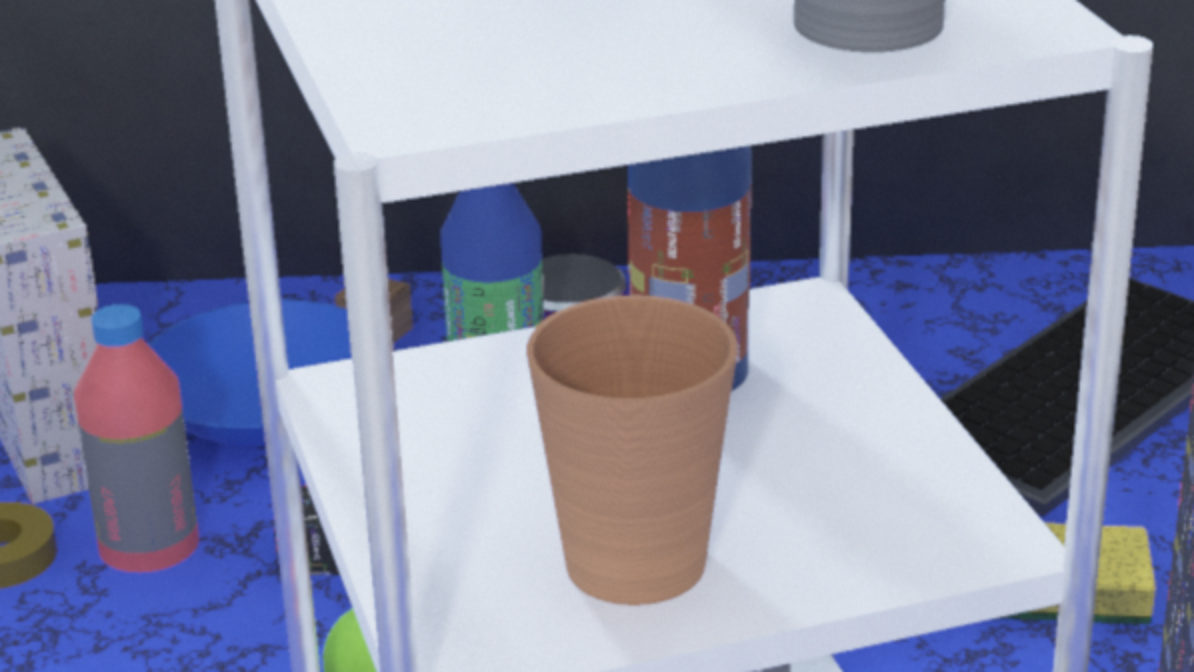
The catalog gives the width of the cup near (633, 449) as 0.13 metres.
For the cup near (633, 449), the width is 0.13 metres.
